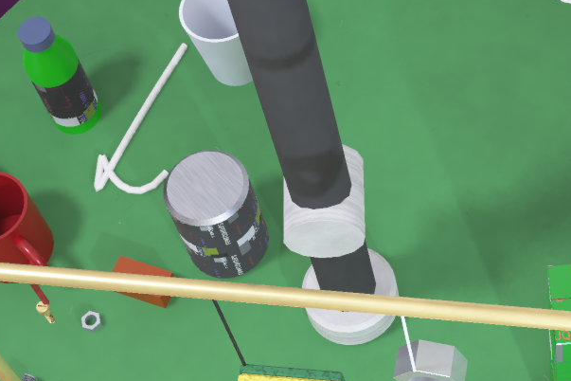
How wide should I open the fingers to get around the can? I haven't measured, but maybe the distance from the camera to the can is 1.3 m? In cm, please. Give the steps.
Depth: about 130.3 cm
Edge pixels: (179, 231), (255, 195)
Size in the image = sqrt((255 - 179)^2 + (231 - 195)^2) = 84 px
Focal length: about 1530 px
Physical size = depth * size in the image / focal length = 130.3 * 84 / 1530 = 7.2 cm
